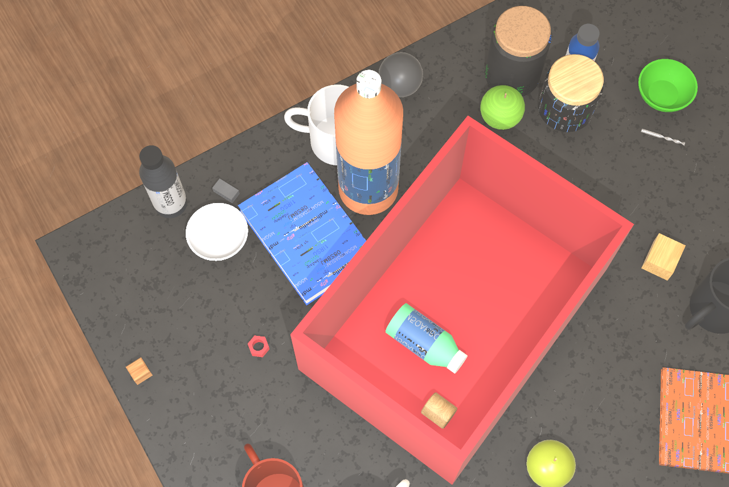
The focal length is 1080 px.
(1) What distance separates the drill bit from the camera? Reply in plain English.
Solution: Depth: 161 centimeters.
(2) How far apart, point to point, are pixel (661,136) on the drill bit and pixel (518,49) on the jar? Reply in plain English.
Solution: My estimate is 27 centimeters.
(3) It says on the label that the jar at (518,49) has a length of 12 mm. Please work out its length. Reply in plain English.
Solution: I think there's been a mix-up: it looks like 12 centimeters, not 12 mm.
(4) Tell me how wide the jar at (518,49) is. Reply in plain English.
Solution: Maybe 8 centimeters.
